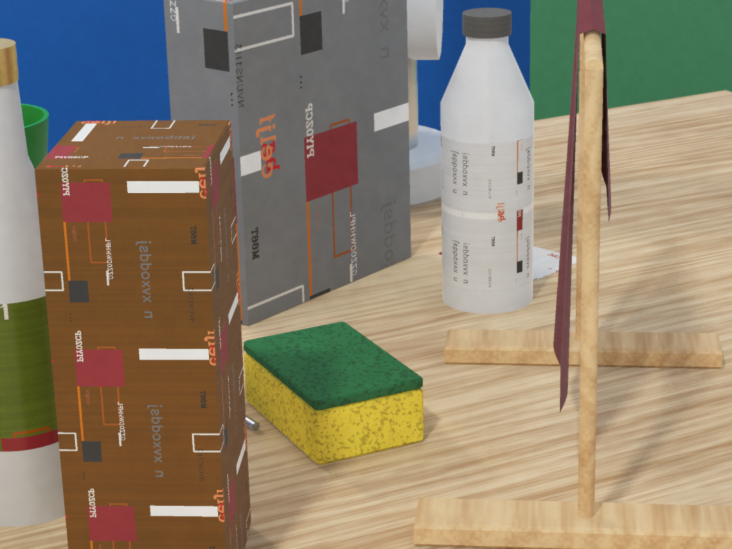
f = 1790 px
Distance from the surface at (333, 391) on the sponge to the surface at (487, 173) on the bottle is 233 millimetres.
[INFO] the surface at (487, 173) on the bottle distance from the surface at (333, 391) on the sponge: 233 millimetres
